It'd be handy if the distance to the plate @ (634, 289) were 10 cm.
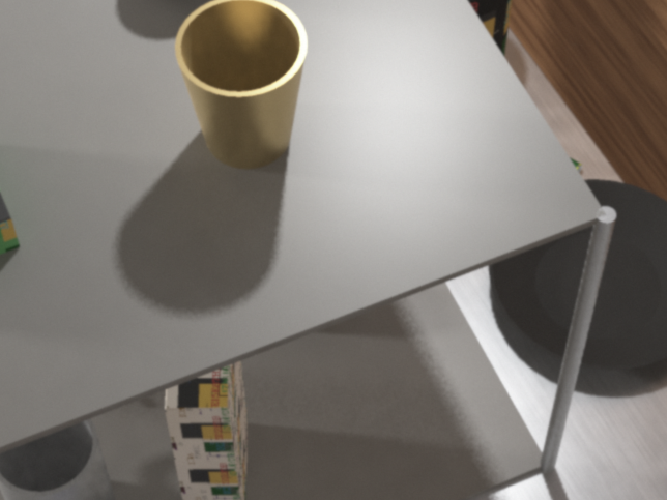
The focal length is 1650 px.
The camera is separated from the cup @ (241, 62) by 90 cm.
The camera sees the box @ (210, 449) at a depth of 100 cm.
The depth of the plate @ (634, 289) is 121 cm.
